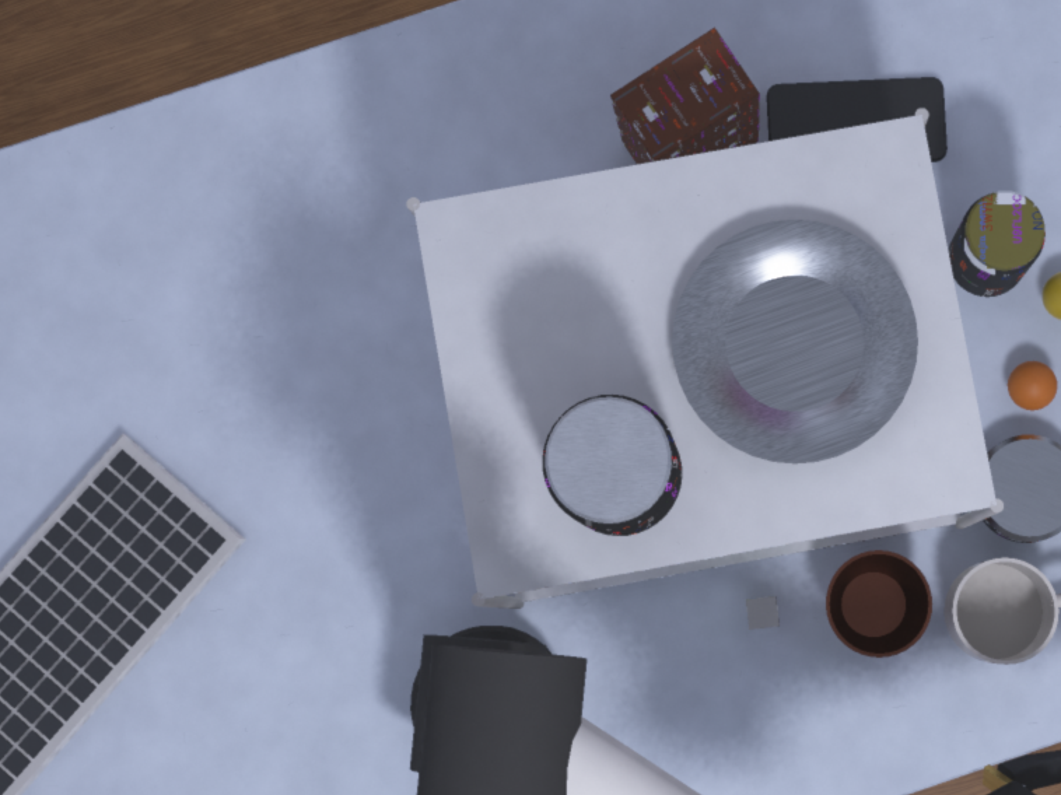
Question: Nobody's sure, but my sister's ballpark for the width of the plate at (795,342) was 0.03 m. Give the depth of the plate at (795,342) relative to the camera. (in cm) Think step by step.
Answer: True size ≈ 16.7 cm
Edge pixels: (708, 255), (881, 427)
Size in pixels = √((881 − 708)² + (427 − 255)²) = 244 px
Focal length ≈ 2300 px
Distance from the camera = focal length × true size / size in pixels = 2300 × 16.7 / 244 = 157.4 cm
